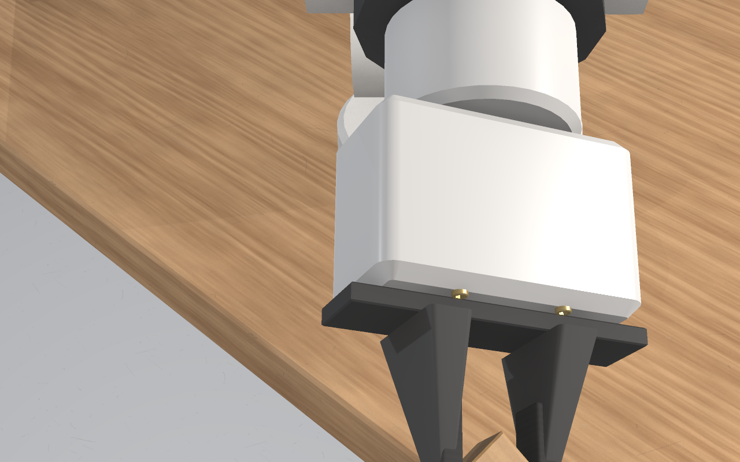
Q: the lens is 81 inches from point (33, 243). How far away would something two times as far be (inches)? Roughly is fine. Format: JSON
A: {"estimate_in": 162}
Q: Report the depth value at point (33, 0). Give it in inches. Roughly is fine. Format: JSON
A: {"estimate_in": 39}
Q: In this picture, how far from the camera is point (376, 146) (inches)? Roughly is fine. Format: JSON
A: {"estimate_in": 15}
